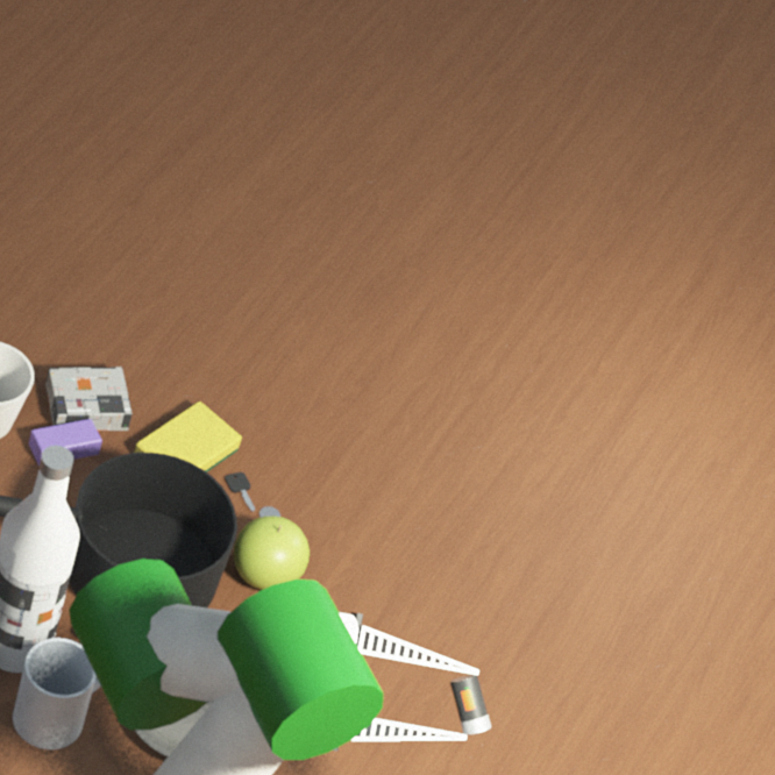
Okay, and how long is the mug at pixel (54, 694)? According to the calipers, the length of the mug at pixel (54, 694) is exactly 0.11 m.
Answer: 0.11 m
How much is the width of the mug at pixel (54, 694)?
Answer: About 0.07 m
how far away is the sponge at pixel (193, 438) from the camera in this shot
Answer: About 2.88 m
